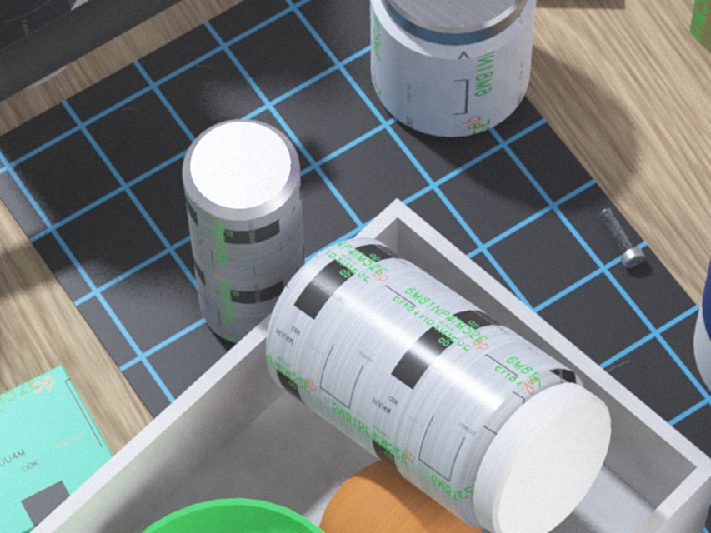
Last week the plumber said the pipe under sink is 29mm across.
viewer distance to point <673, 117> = 1416mm
